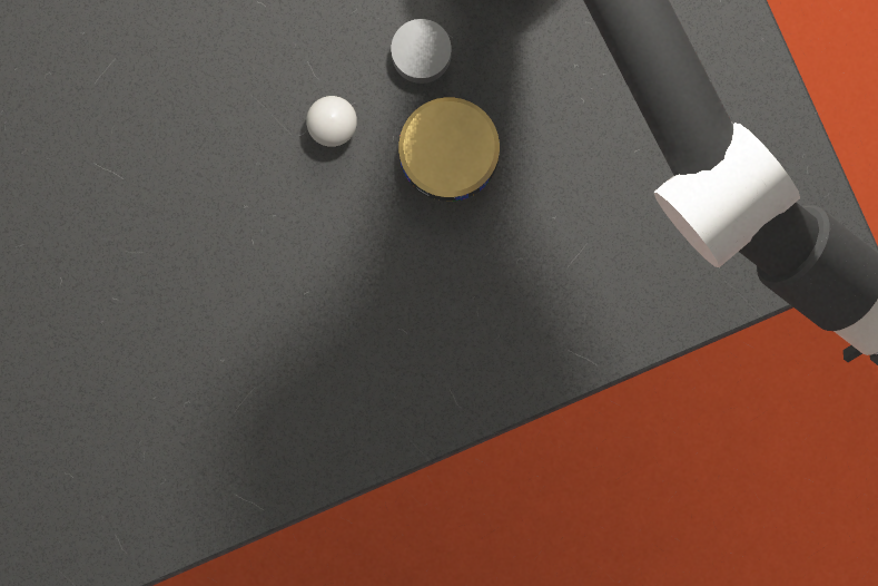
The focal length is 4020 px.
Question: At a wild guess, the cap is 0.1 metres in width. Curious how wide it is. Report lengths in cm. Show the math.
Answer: Depth ≈ 340.5 cm
Edge pixels: (392, 51), (451, 51)
Size in pixels = 451 − 392 = 59 px
Real size = depth × size in pixels ÷ focal length = 340.5 × 59 ÷ 4020 = 5.0 cm
